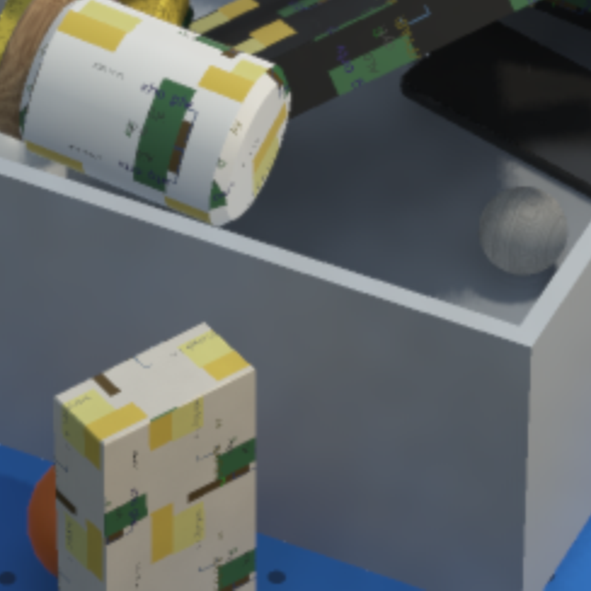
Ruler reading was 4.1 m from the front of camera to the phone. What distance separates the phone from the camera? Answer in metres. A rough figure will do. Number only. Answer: 4.1
